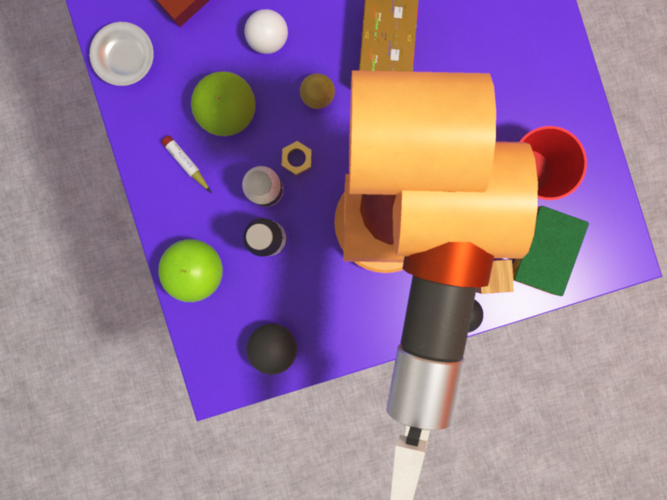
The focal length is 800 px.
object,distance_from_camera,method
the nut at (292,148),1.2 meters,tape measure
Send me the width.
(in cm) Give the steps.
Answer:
Distance from the camera = 120.0 cm, as given
Opposite edges: (282, 158), (311, 158)
Apparent size = 311 - 282 = 29 px
Real size = distance from the camera * apparent size / focal length = 120.0 * 29 / 800 = 4.3 cm
